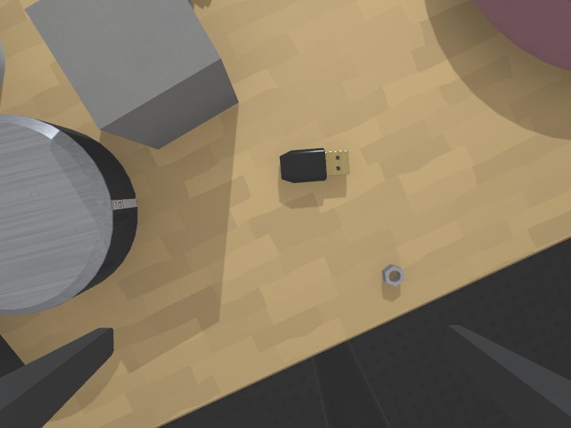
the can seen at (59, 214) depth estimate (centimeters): 13.5
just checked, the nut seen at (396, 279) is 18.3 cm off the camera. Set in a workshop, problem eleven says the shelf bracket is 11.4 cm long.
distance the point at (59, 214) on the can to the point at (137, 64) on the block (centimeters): 7.4
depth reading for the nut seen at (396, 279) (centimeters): 18.3
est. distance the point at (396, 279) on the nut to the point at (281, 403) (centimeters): 98.9
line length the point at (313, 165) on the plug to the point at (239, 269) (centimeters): 7
